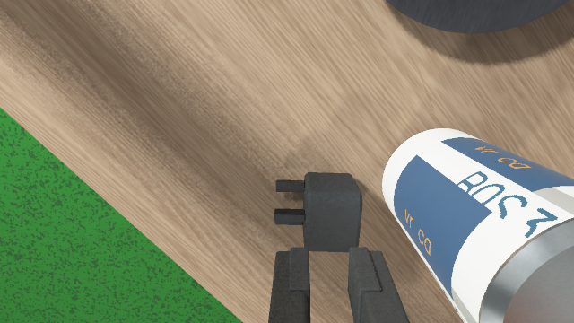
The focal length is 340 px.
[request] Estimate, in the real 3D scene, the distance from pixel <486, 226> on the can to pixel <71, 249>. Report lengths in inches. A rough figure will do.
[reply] ~55 inches
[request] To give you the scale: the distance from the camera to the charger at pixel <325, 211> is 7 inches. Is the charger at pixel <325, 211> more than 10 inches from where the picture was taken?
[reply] Nope
